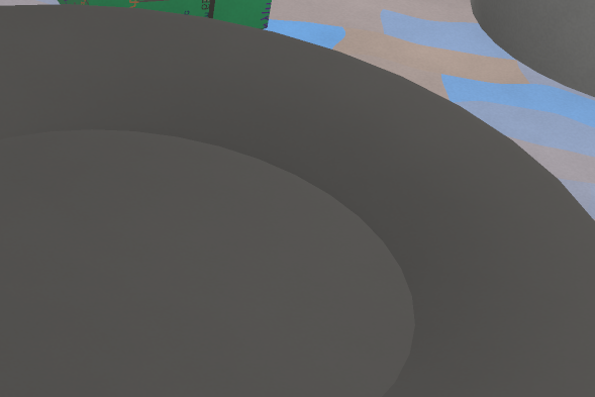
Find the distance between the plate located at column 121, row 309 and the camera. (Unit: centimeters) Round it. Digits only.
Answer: 33
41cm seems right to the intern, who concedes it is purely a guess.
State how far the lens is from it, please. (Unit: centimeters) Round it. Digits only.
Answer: 33
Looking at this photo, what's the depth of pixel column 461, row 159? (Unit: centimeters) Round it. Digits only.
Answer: 39
